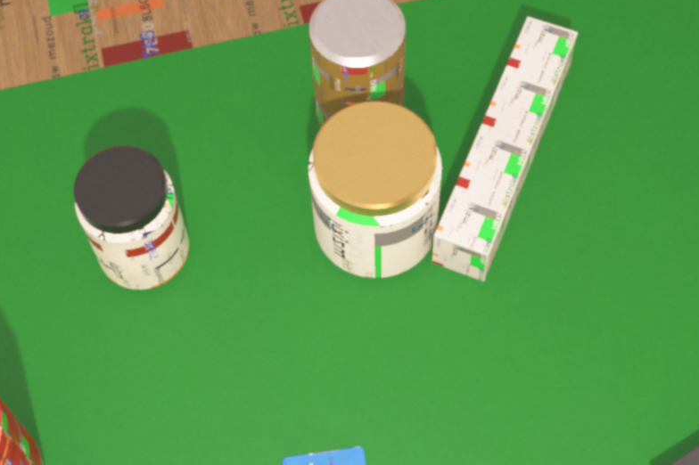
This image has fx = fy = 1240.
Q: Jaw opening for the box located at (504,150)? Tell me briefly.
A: The width across the box located at (504,150) works out to 0.042 m.
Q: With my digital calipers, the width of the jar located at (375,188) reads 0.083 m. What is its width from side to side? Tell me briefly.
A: The jar located at (375,188) has a width of 0.083 m.
